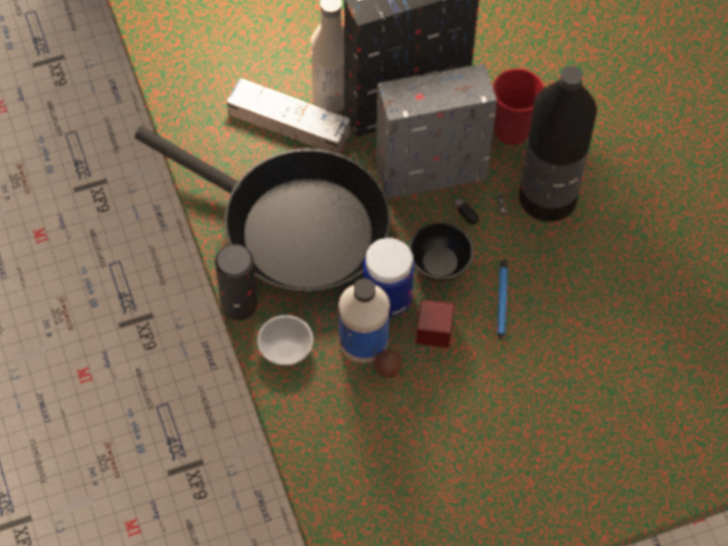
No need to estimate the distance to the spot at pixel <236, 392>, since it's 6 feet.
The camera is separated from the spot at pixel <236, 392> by 6 feet.
